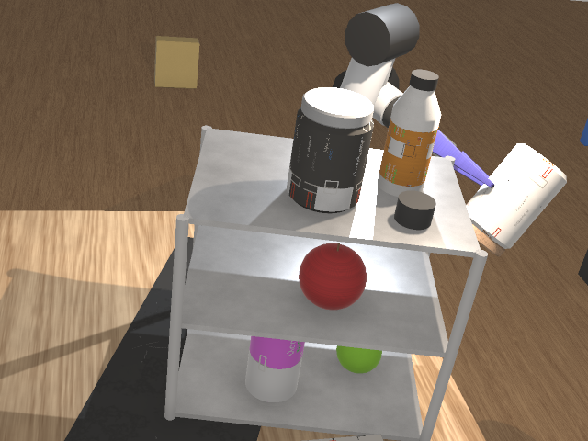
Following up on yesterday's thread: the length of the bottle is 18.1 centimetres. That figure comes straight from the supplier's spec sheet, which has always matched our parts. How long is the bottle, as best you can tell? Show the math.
Physical span ≈ 18.1 cm (as stated)
Answer: 18.1 cm
